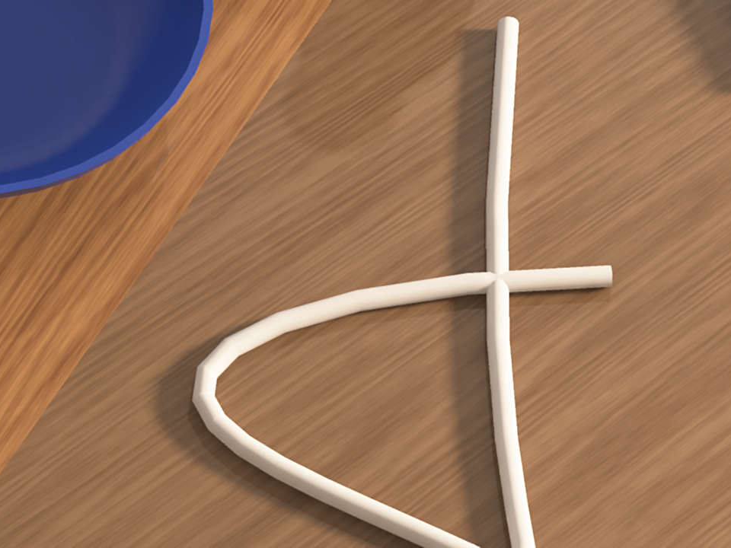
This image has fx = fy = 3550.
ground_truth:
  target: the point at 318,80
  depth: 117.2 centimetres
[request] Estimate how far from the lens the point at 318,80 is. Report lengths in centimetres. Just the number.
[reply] 117.2
